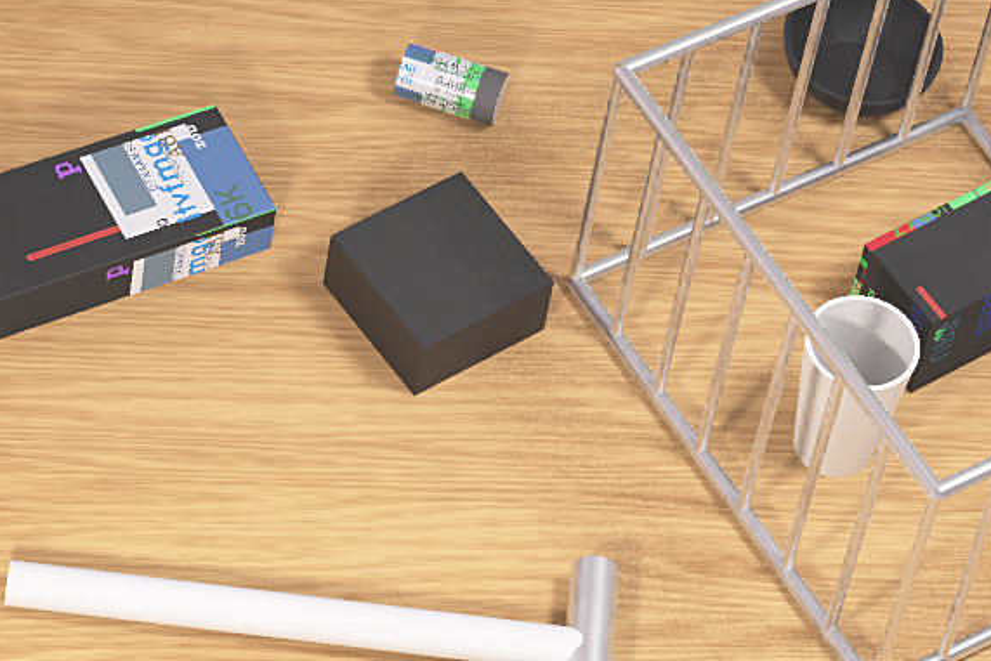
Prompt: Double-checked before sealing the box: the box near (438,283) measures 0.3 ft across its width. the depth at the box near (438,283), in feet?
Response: 9.5 ft

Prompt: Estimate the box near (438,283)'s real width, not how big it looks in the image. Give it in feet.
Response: 0.3 ft

